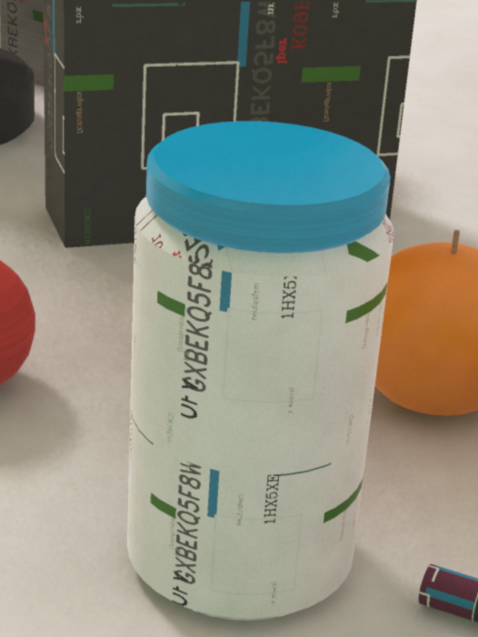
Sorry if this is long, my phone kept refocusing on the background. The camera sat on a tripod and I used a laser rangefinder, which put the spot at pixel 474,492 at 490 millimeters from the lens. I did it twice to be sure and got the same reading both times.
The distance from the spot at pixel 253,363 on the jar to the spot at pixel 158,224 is 47 millimeters.
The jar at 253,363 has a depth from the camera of 370 millimeters.
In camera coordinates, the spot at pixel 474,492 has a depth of 490 millimeters.
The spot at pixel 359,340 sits 381 millimeters from the camera.
